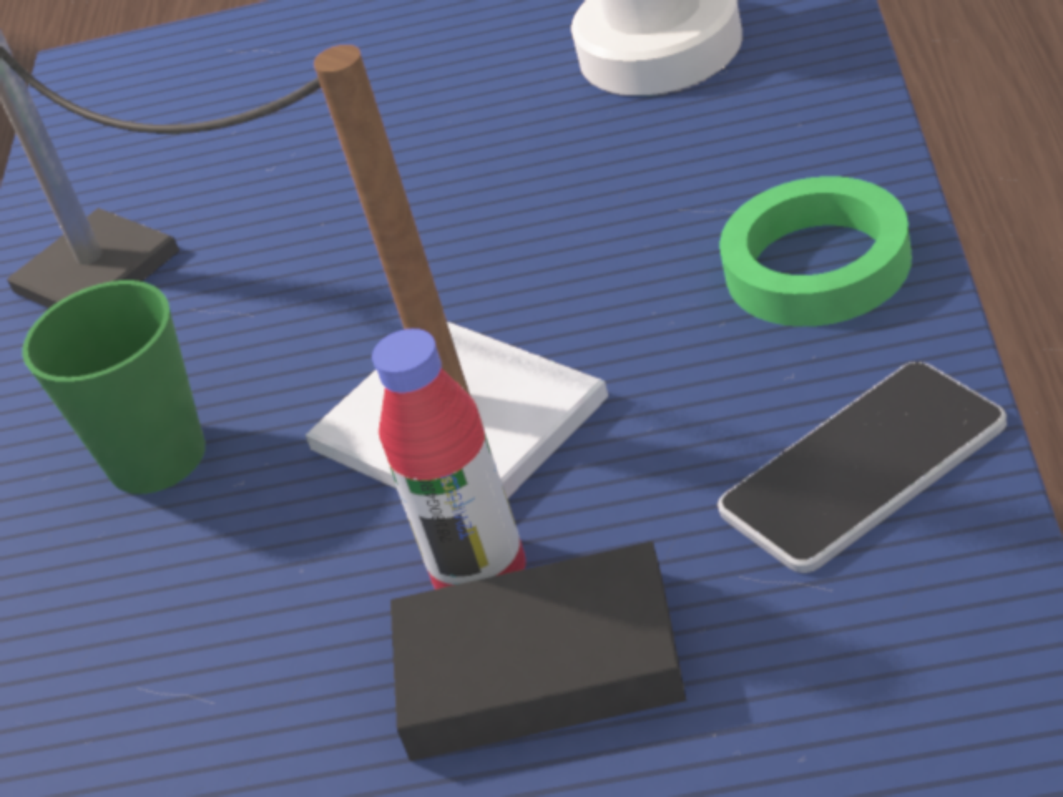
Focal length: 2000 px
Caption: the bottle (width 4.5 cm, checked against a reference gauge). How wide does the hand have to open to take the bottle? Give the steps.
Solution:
Real size ≈ 4.5 cm (from the question)
No estimate is needed, so the answer is 4.5 cm.
